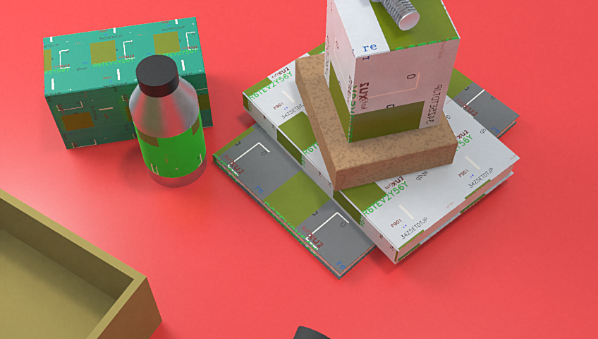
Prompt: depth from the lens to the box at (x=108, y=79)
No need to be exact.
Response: 62 centimetres

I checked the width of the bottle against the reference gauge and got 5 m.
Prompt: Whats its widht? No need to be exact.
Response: It looks closer to 5 centimetres, so I'd double-check that 5 m.

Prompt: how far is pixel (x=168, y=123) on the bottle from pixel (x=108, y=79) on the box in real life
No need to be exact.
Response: 8 centimetres

